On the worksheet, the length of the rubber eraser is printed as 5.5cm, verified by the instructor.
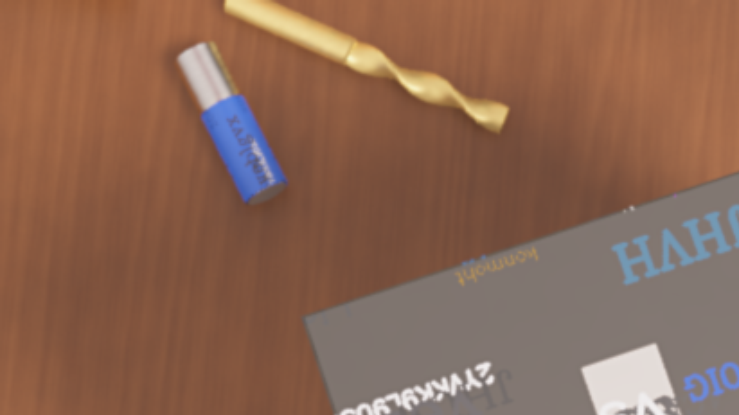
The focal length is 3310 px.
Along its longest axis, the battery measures 5.1cm.
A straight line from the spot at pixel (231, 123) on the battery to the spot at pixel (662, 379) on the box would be 26.6cm long.
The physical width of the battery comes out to 1.4cm.
